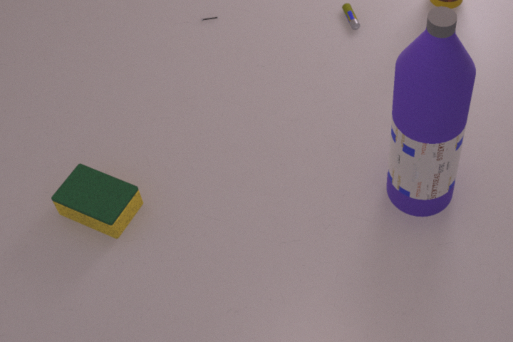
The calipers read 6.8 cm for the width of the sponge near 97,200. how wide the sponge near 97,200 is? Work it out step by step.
Actual size = 6.8 cm, as given
There's nothing to calculate: the width is 6.8 cm.
